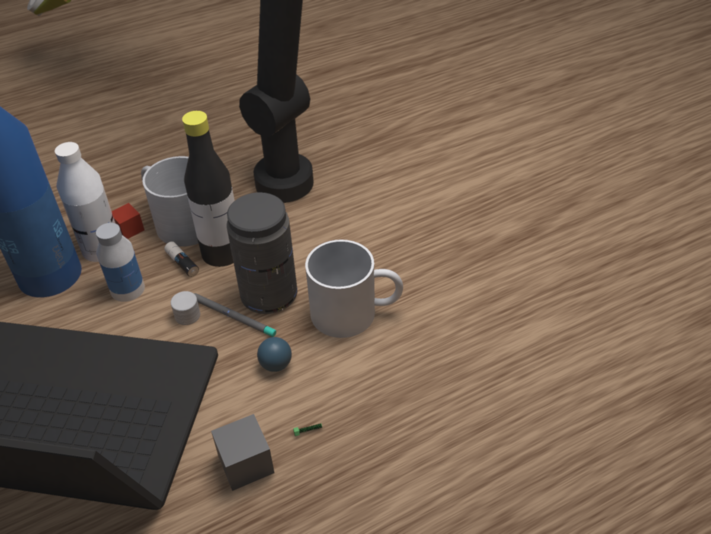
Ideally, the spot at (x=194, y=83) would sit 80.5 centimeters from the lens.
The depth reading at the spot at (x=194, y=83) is 145.4 centimeters.
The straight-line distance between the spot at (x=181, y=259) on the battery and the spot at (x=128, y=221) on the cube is 11 centimeters.
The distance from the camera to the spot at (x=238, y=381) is 98 centimeters.
